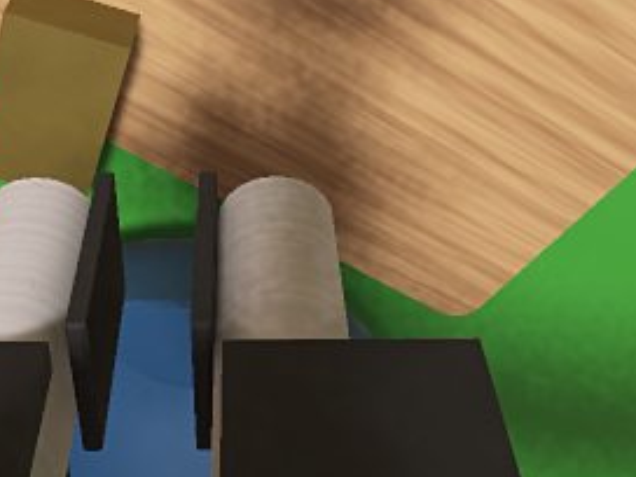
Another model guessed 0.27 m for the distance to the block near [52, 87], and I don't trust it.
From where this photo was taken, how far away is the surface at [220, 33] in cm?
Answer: 32.6
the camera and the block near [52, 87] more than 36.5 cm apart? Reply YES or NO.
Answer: NO
